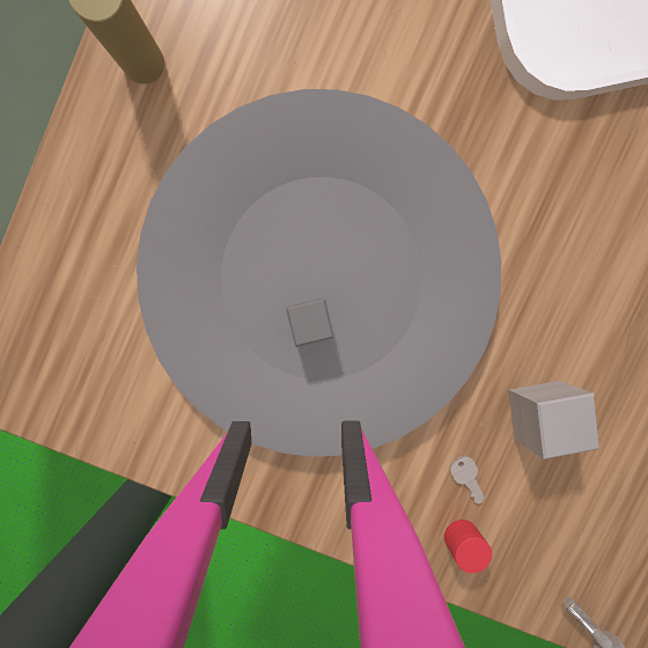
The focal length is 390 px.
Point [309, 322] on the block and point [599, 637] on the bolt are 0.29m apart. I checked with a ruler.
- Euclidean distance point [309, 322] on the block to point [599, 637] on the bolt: 0.29m
